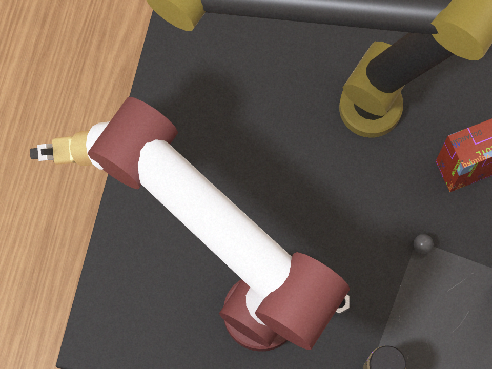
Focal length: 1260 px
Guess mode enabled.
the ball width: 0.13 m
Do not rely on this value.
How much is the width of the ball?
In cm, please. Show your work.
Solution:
Depth ~ 236.3 cm
Edge pixels: (413, 243), (433, 243)
Size in the image = 433 - 413 = 20 px
Physical size = depth * size in the image / focal length = 236.3 * 20 / 1260 = 3.8 cm
